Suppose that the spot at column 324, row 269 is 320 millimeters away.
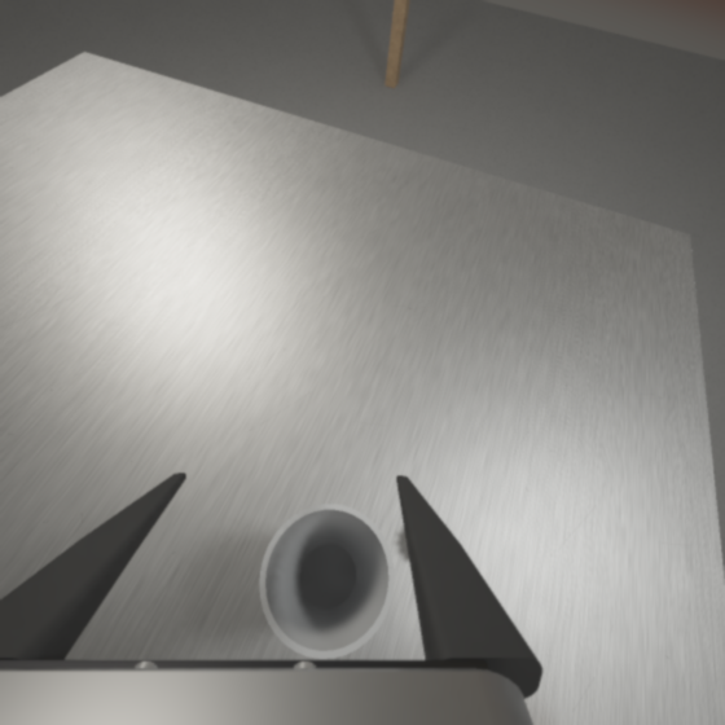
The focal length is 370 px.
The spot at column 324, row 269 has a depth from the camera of 320 millimeters.
